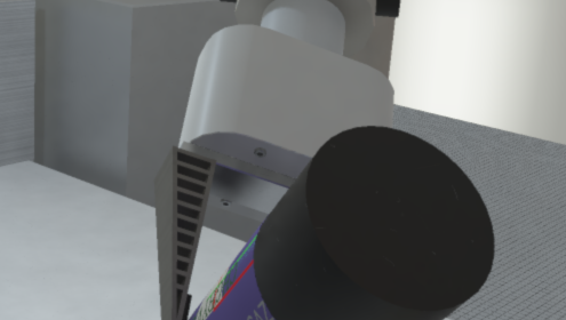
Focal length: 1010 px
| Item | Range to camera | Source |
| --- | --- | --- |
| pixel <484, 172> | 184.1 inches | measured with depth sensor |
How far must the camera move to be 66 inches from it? 118.1 inches
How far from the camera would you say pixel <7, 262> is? 53.7 inches
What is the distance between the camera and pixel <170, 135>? 70.2 inches
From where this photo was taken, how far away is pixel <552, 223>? 159.5 inches
